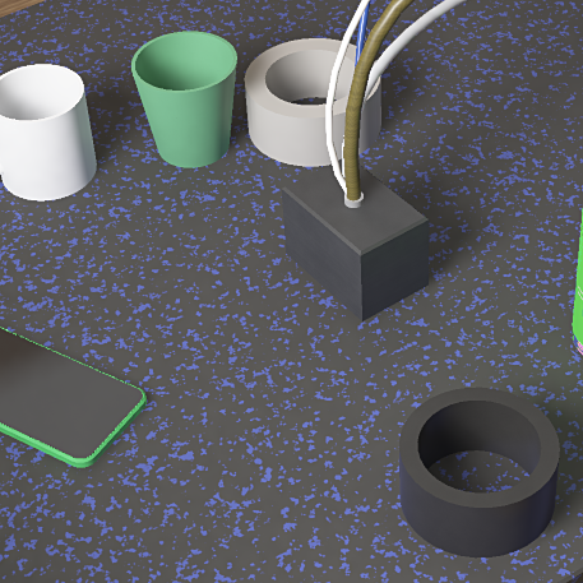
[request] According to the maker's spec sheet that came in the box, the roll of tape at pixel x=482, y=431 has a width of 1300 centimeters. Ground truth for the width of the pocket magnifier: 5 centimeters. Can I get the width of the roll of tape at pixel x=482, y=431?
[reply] That 1300 centimeters doesn't fit this picture. I'd estimate 9.5 centimeters.
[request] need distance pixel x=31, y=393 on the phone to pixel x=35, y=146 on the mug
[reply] Approx. 22.2 centimeters.
